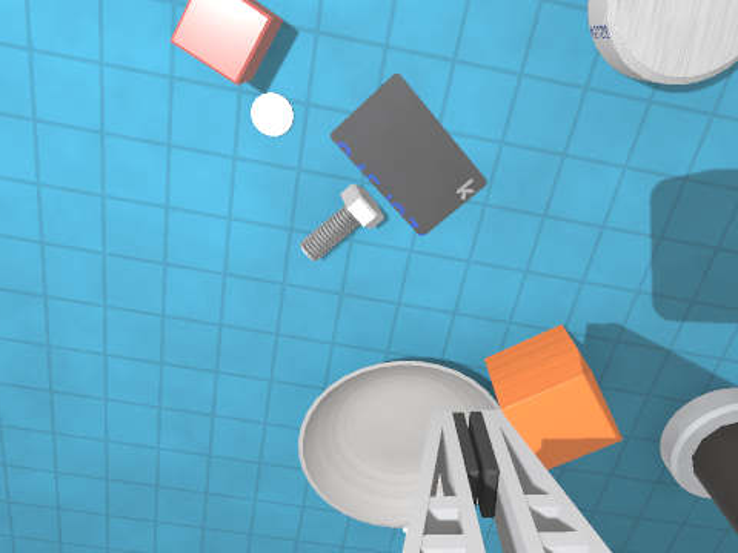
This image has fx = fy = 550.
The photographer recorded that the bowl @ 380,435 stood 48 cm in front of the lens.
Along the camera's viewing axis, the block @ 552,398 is 38.5 cm out.
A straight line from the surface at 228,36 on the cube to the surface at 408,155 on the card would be 13.9 cm long.
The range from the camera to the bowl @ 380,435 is 48 cm.
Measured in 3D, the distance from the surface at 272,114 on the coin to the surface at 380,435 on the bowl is 28.2 cm.
